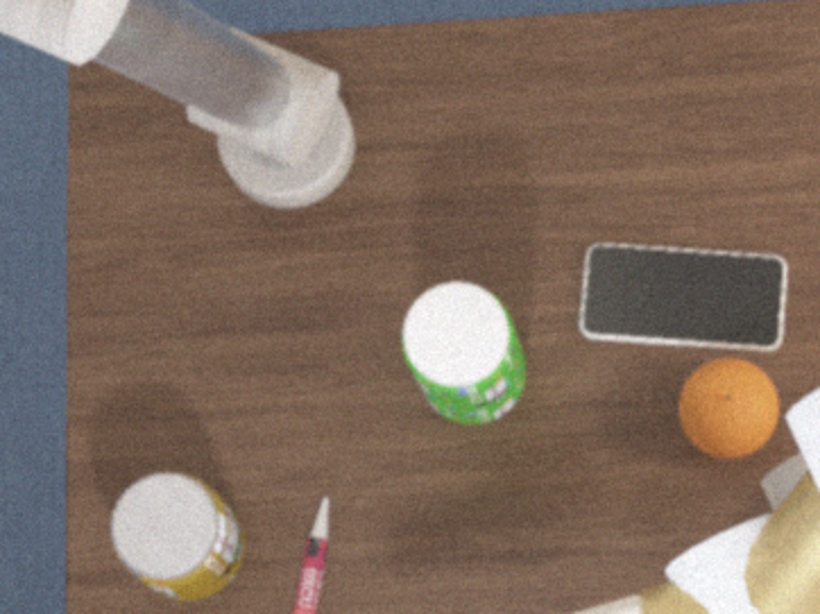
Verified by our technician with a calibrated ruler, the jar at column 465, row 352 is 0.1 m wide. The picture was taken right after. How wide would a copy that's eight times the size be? 0.8 m
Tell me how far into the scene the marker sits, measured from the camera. 2.67 m
